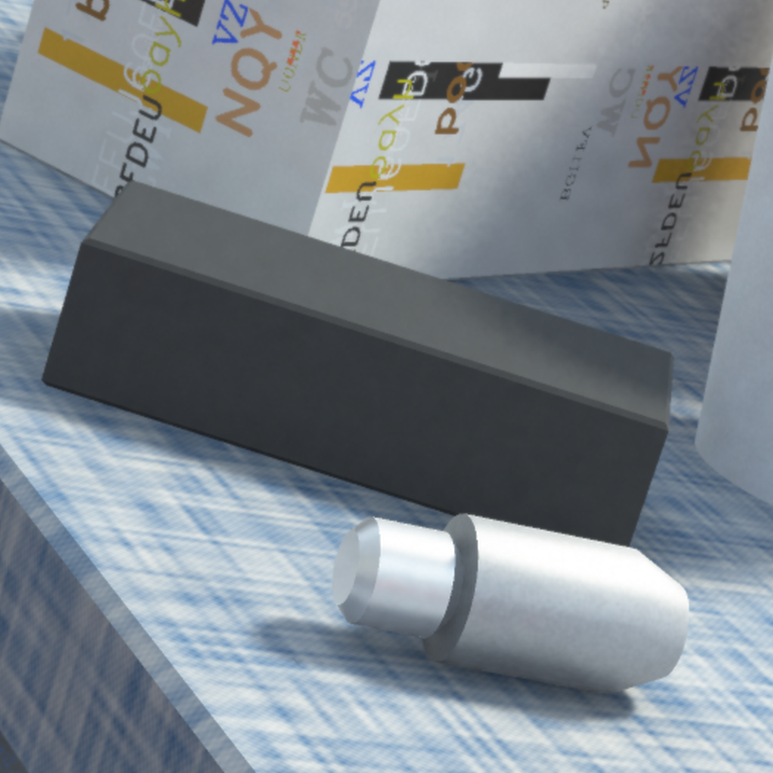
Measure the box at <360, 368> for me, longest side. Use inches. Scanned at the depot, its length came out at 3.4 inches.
3.4 inches.

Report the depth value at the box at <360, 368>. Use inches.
20.1 inches.

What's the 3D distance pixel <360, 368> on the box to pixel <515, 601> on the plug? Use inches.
2.7 inches.

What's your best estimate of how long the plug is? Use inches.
1.8 inches.

